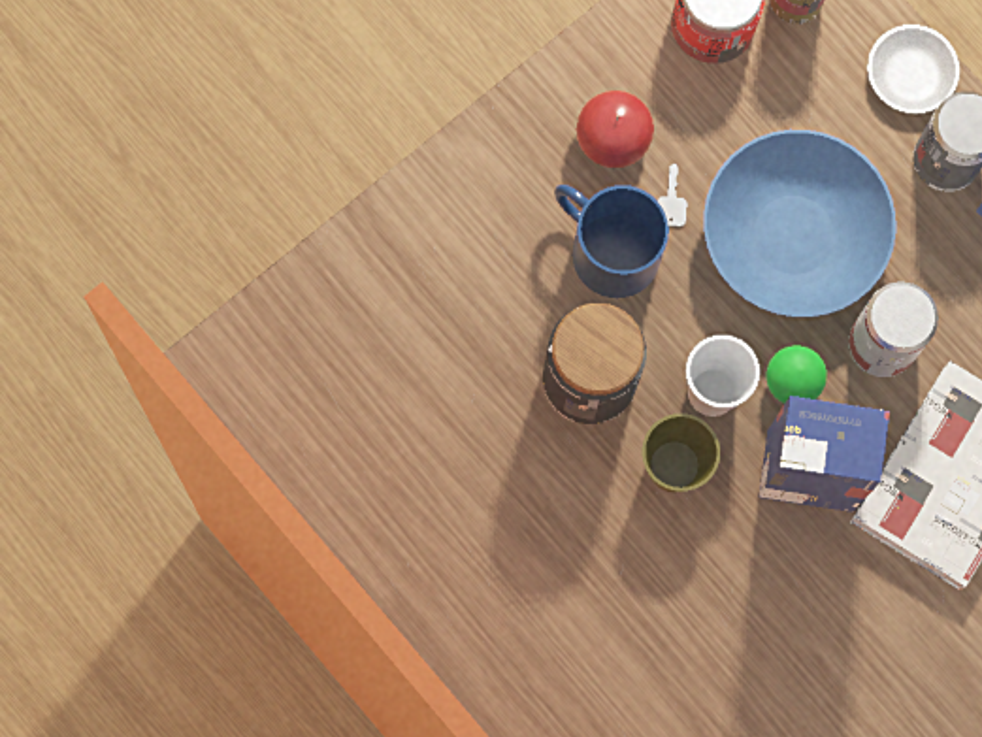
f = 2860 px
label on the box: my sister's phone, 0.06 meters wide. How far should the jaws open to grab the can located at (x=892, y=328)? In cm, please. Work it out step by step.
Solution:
Distance ≈ 259.9 cm
Endpoints: (865, 309), (921, 351)
Span in pixels = √((921 − 865)² + (351 − 309)²) = 70 px
Physical span = distance × span in pixels ÷ focal length = 259.9 × 70 ÷ 2860 = 6.4 cm
